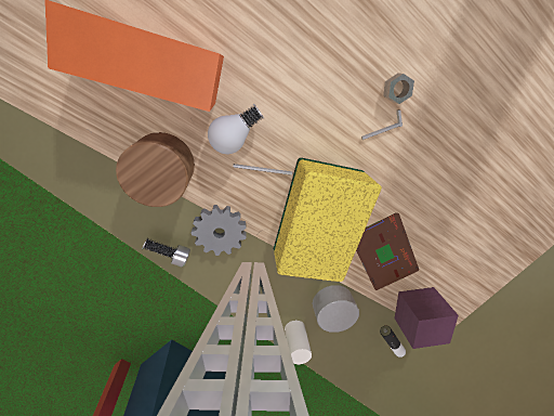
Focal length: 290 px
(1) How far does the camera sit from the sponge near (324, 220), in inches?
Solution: 9.2
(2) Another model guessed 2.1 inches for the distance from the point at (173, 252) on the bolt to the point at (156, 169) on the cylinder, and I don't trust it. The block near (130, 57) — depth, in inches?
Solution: 6.5
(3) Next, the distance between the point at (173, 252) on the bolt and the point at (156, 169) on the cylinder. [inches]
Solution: 3.6
